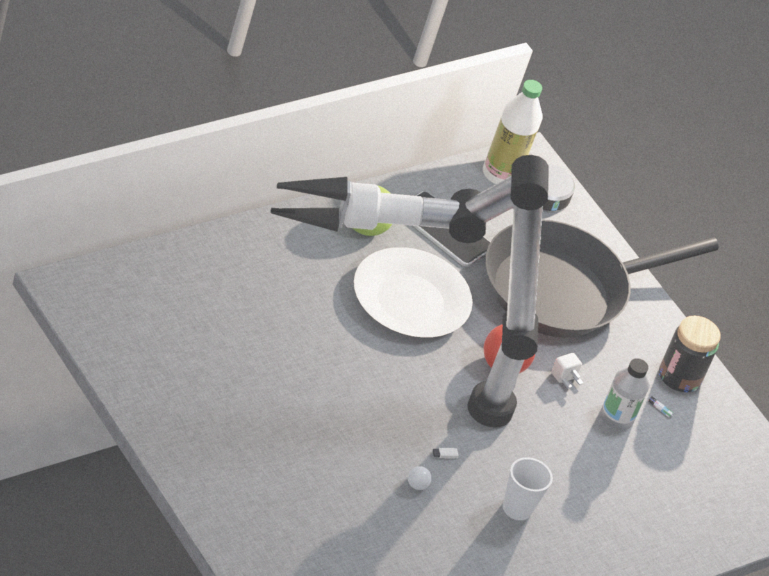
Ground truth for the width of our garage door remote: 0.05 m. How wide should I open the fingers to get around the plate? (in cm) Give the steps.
Depth ≈ 543.8 cm
Edges: (357, 270), (469, 313)
Size in the image = √((469 − 357)² + (313 − 270)²) = 120 px
Focal length ≈ 3460 px
True size = depth × size in the image ÷ focal length = 543.8 × 120 ÷ 3460 = 18.9 cm
